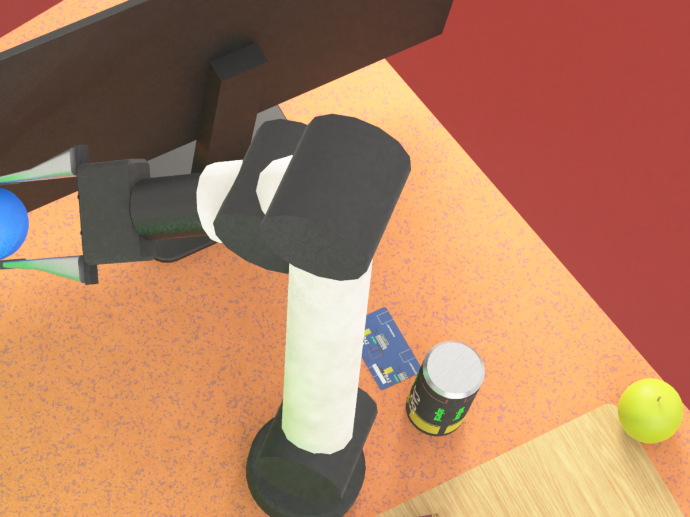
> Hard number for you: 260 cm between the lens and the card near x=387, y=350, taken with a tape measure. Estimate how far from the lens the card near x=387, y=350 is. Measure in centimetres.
That's given as 260 cm.
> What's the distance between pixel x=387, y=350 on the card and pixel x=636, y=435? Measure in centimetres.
29 cm
